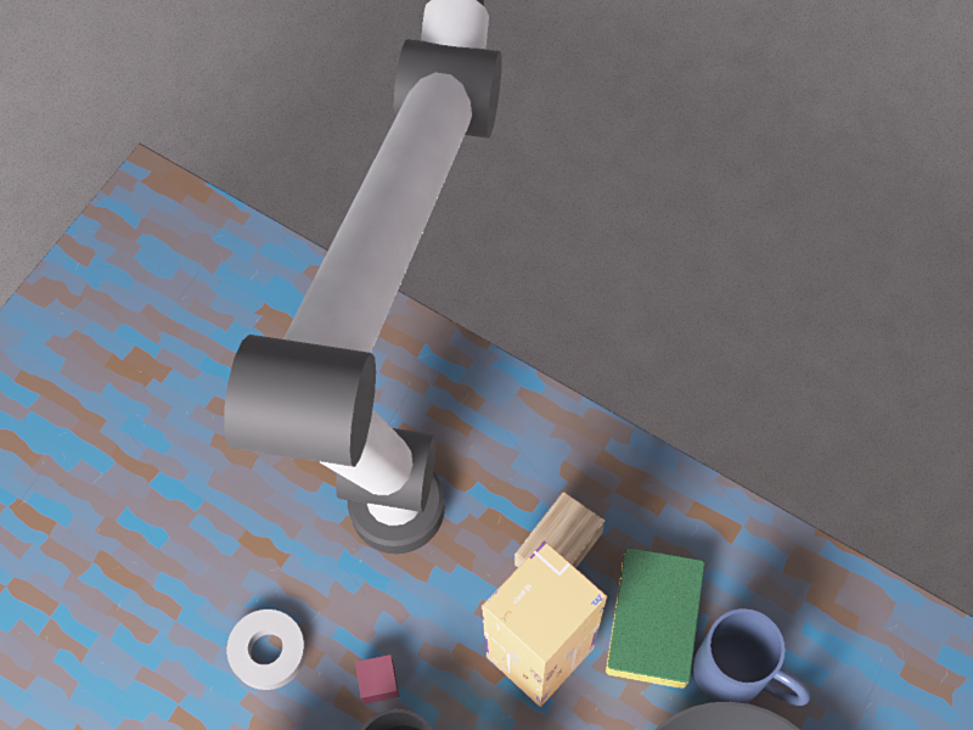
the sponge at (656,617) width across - 73 millimetres.
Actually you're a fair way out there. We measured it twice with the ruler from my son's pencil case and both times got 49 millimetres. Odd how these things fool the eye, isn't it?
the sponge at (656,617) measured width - 49 millimetres.
